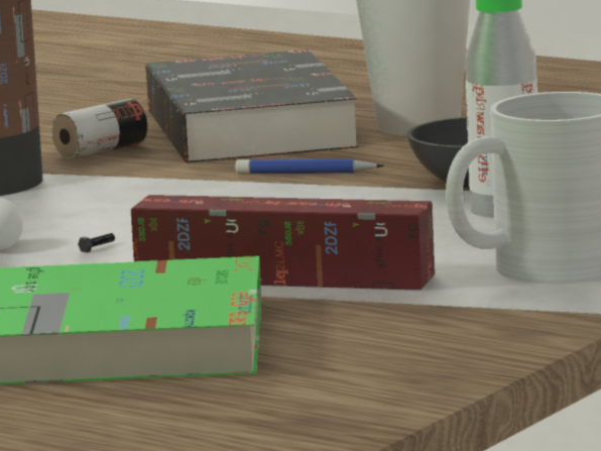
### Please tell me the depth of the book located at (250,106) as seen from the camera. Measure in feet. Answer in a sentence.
Seen from the camera, the book located at (250,106) lies at a depth of 8 ft.

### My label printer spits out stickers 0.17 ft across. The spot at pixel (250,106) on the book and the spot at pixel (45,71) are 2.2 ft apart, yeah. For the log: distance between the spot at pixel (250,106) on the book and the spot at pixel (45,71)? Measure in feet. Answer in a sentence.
Between the spot at pixel (250,106) on the book and the spot at pixel (45,71), the distance is 2.2 ft.

